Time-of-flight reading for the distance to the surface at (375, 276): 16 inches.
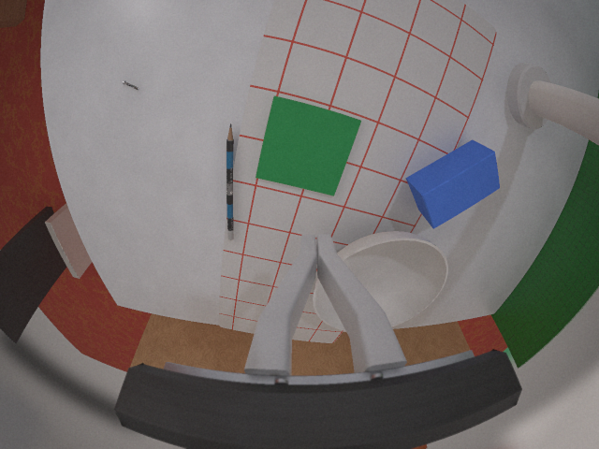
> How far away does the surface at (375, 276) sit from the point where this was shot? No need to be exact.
16 inches
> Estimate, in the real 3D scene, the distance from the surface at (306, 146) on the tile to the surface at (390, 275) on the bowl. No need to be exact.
around 11 inches
